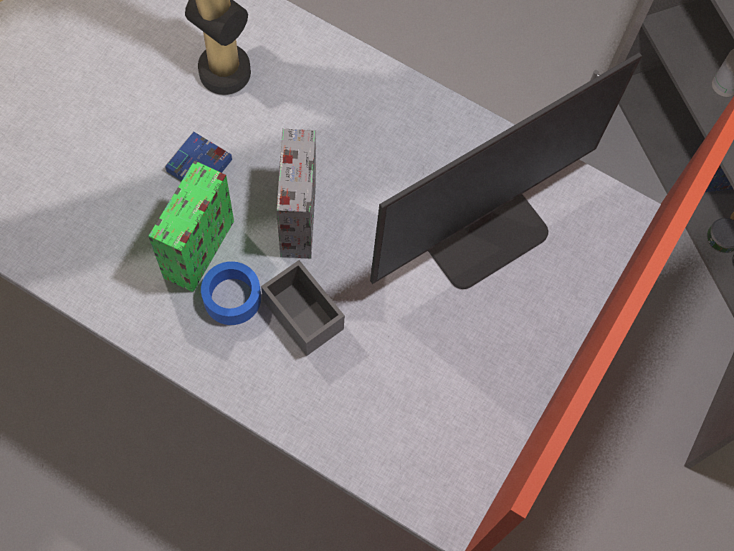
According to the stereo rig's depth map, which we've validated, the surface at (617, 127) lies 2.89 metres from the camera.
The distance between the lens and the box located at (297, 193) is 1.84 metres.
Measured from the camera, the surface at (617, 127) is 2.89 metres away.
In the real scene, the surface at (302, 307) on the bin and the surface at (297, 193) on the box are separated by 0.24 metres, point to point.
